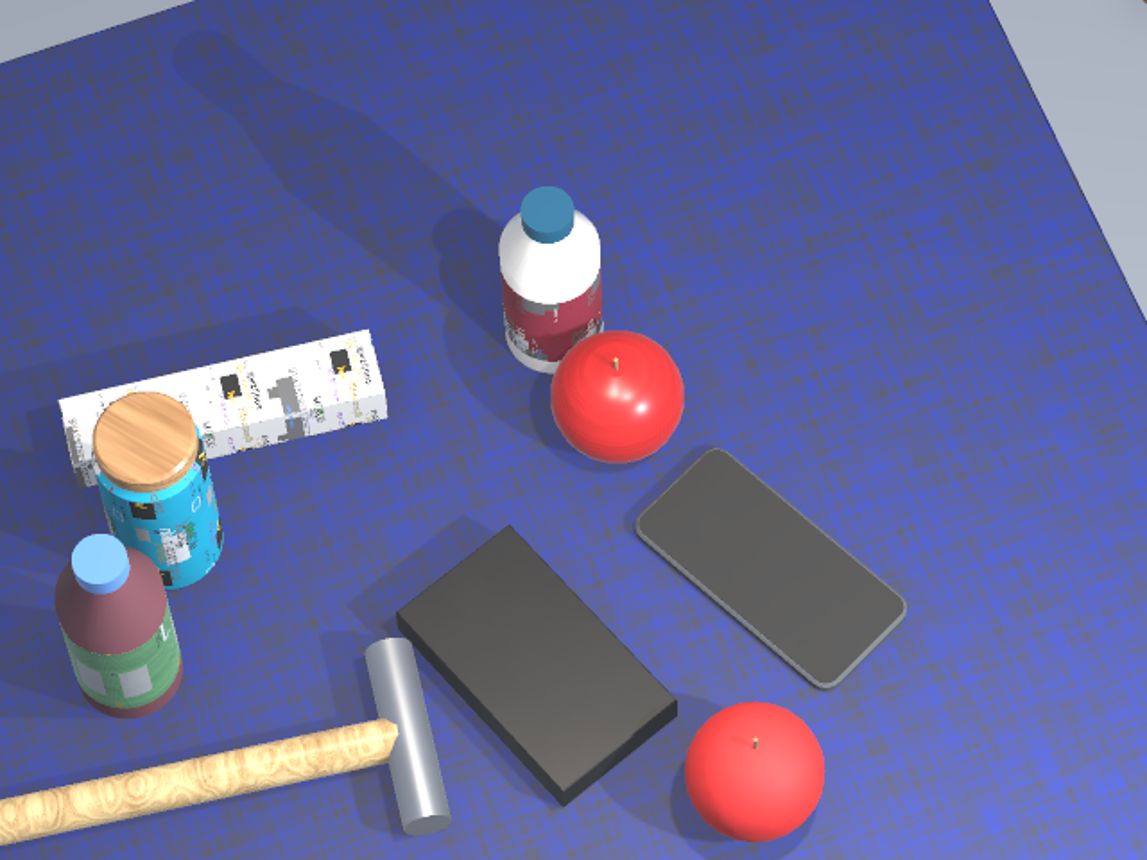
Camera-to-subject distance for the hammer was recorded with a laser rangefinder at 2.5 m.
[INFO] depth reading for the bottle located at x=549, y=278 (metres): 2.54
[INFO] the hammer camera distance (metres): 2.5
